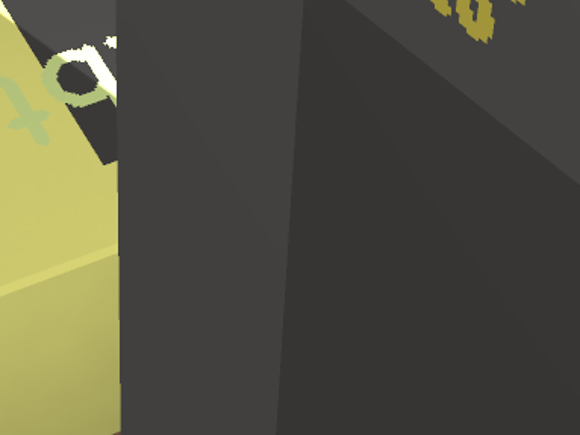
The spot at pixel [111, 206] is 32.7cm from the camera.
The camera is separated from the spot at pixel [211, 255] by 23cm.
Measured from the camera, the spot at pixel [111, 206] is 32.7cm away.
